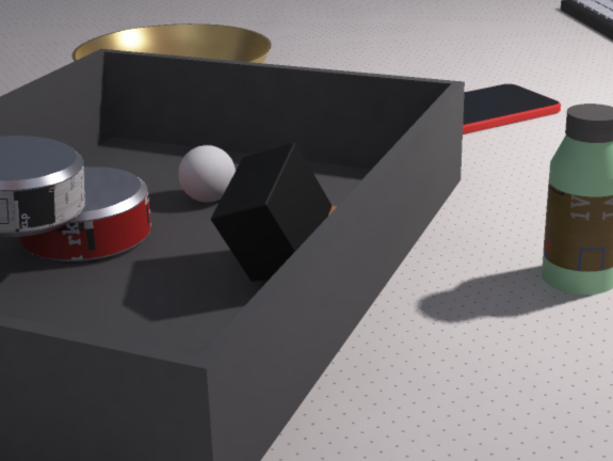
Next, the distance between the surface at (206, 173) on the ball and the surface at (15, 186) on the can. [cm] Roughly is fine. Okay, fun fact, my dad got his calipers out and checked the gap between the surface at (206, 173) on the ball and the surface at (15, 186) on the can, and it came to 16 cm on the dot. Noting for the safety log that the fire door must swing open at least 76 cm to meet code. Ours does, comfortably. 16 cm
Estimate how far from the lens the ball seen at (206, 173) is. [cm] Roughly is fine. 73 cm
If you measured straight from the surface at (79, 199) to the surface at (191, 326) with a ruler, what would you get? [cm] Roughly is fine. 11 cm
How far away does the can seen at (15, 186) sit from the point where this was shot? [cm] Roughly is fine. 60 cm
